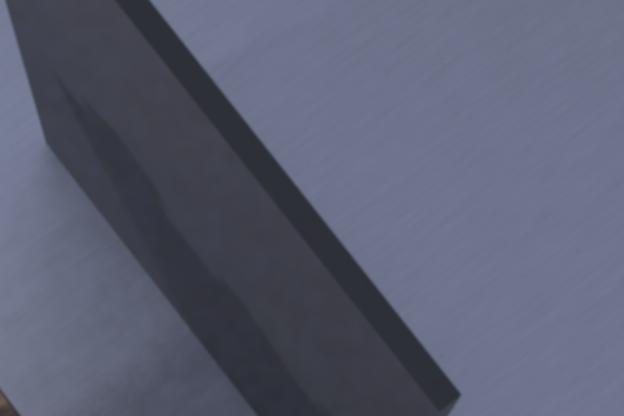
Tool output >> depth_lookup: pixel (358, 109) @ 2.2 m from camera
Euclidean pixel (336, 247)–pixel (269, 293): 0.25 m.
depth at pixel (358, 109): 2.2 m.
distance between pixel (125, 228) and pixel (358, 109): 0.25 m.
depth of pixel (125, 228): 2.07 m.
